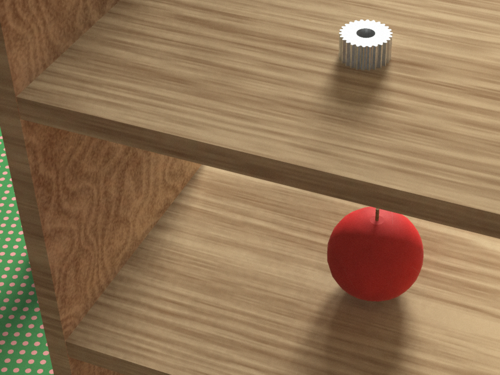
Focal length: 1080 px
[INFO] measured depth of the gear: 0.636 m
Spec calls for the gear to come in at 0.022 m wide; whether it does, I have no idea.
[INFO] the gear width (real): 0.031 m
